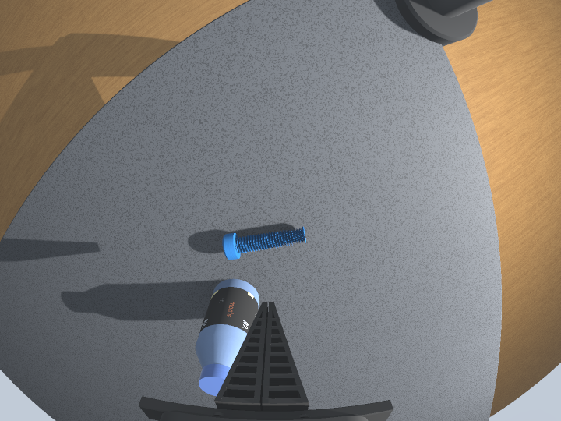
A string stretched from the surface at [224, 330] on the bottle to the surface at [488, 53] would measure 61.1 inches.
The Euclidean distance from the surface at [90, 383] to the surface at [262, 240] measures 20 inches.
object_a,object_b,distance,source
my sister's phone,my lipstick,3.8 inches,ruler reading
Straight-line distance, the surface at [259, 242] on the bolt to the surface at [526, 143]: 65.5 inches.
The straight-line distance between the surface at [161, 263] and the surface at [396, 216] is 10 inches.
